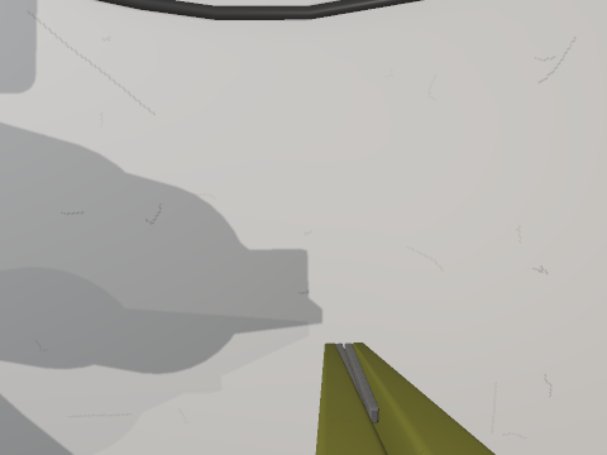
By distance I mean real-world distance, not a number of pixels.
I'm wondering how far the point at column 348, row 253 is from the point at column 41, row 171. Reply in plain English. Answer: ~105 mm
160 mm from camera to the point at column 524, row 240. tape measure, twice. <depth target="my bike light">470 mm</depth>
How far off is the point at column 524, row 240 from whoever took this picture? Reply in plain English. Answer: No need to estimate: it's 160 mm.
